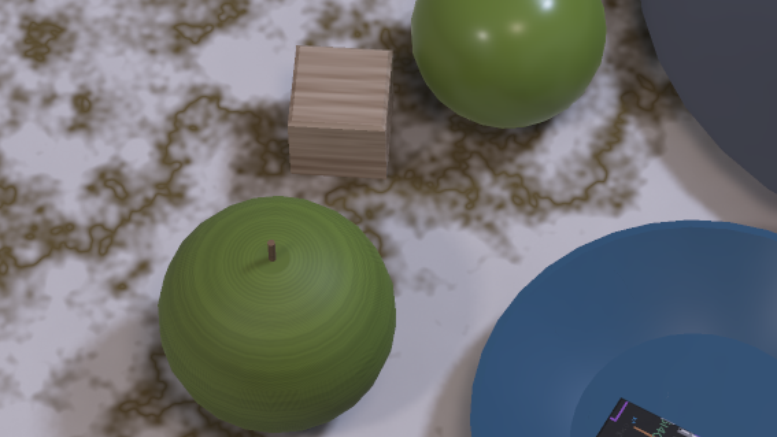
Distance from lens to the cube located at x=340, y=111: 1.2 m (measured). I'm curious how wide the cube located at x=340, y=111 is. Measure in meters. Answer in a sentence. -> The true width of the cube located at x=340, y=111 is 0.04 m.
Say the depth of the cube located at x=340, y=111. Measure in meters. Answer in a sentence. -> The cube located at x=340, y=111 has a depth from the camera of 1.2 m.
